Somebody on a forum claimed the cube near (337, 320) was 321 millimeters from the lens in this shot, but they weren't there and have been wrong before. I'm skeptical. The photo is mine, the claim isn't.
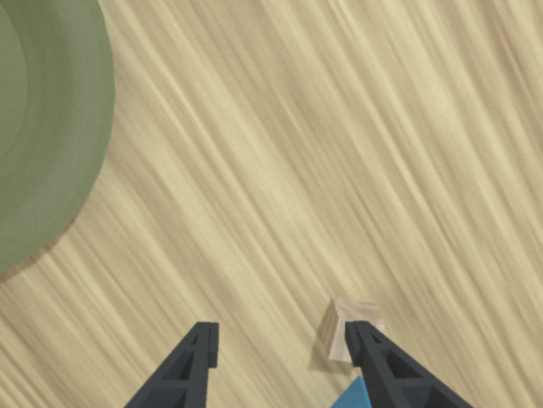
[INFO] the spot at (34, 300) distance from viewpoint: 317 millimeters.
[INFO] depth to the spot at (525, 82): 293 millimeters.
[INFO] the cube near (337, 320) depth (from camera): 305 millimeters.
